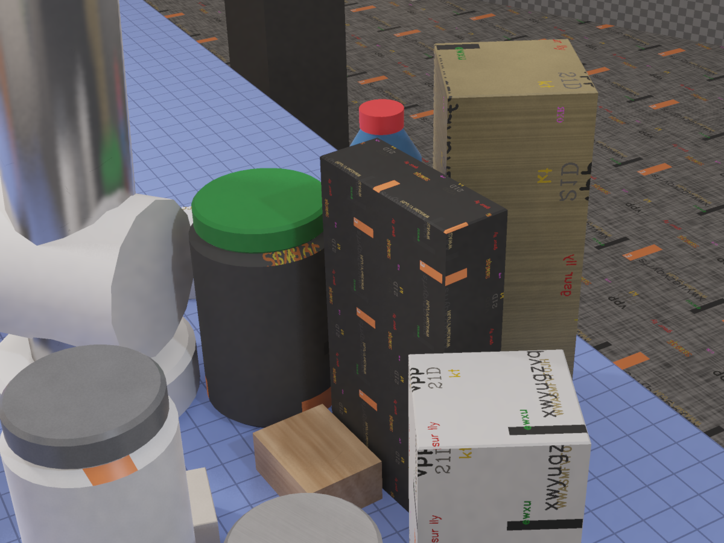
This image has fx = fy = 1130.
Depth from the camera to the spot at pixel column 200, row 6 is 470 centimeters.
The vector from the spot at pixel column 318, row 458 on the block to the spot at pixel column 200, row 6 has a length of 414 centimeters.
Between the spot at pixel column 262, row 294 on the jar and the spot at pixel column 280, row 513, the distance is 22 centimeters.
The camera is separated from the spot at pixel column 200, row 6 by 470 centimeters.
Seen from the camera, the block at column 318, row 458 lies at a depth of 80 centimeters.
